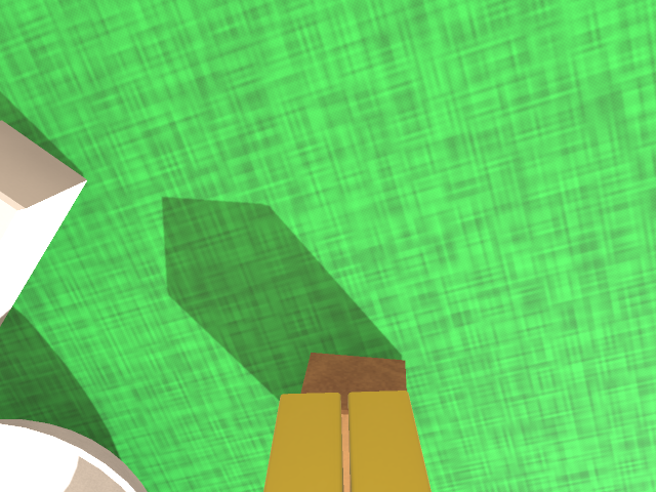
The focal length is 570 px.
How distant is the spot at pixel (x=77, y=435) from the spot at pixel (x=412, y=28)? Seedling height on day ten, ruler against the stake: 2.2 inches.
6.7 inches.
